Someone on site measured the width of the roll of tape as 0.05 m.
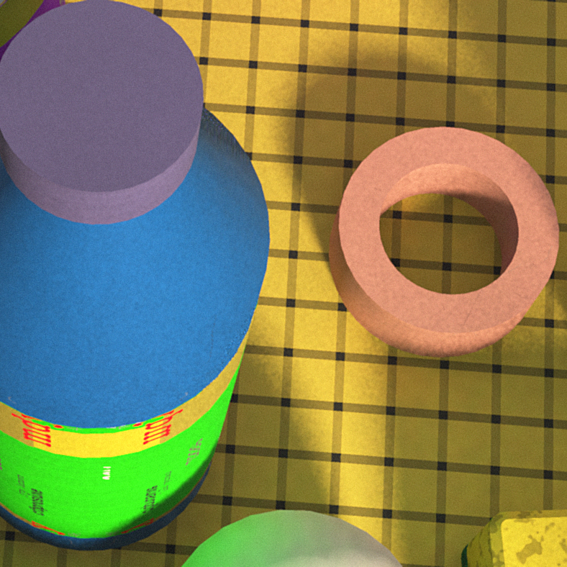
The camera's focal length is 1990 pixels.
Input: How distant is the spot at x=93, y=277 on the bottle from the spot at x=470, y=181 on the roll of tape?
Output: 0.186 m
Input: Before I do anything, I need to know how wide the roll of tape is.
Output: I'll go with the given 0.05 m.
